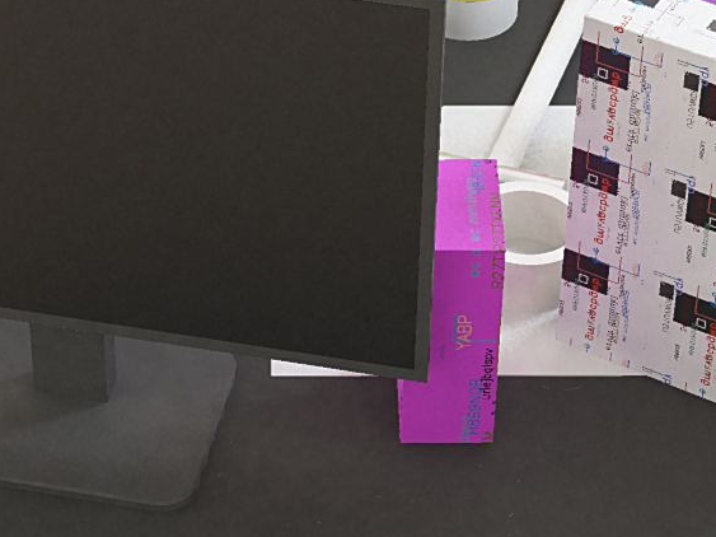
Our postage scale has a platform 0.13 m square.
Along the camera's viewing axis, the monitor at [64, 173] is 1.88 m out.
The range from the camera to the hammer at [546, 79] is 2.31 m.
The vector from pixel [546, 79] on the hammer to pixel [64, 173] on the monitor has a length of 0.56 m.
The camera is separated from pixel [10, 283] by 1.96 m.
